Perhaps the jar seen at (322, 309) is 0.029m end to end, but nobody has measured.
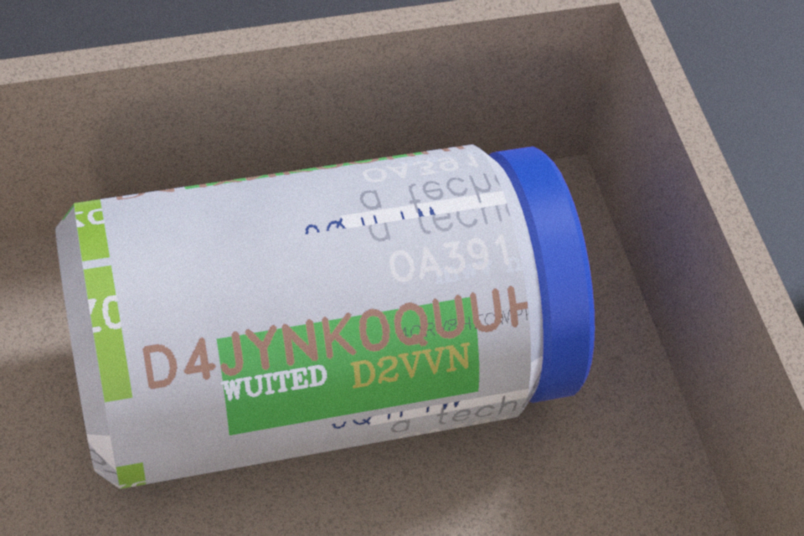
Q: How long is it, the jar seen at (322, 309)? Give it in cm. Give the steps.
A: Depth ≈ 42.2 cm
Endpoints: (72, 350), (588, 264)
Span in pixels = sqrt((588 - 72)^2 + (350 - 264)^2) = 523 px
Focal length ≈ 1590 px
True span = depth * span in pixels / focal length = 42.2 * 523 / 1590 = 13.9 cm
